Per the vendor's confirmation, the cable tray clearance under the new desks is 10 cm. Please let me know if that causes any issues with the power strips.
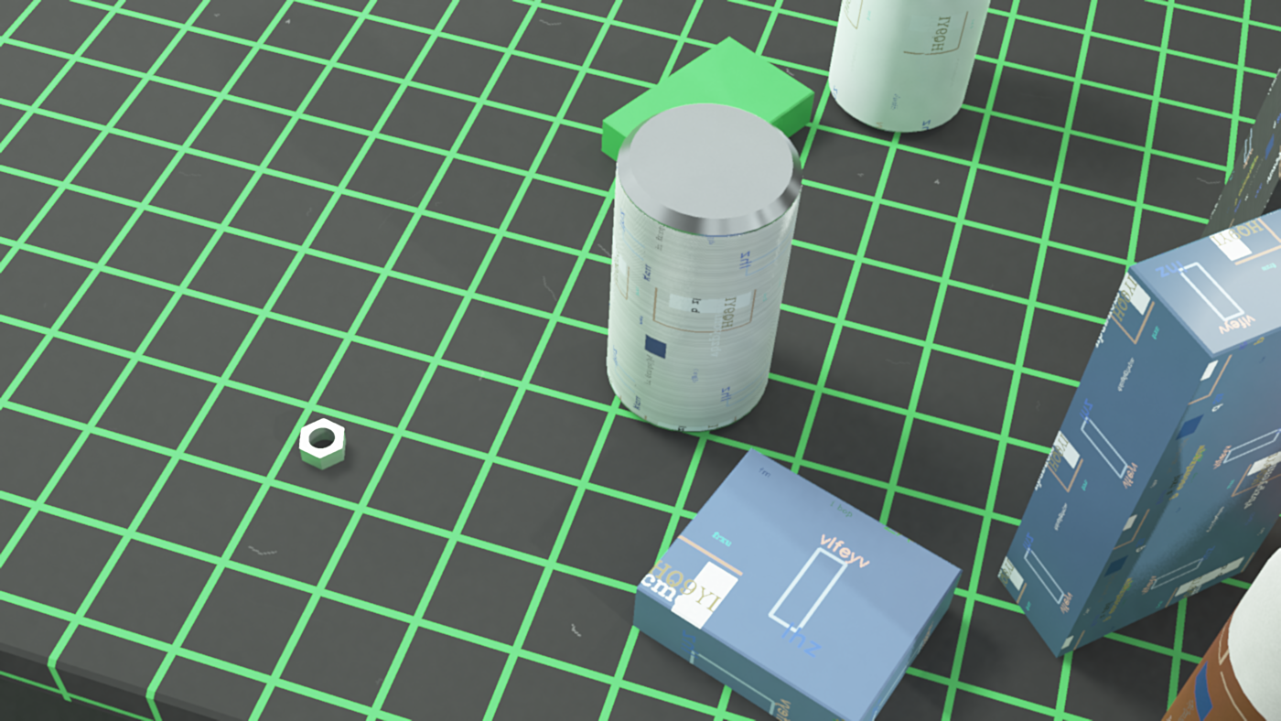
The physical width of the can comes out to 6.4 cm.
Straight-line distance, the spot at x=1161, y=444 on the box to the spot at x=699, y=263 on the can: 16.7 cm.
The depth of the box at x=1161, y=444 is 48.2 cm.
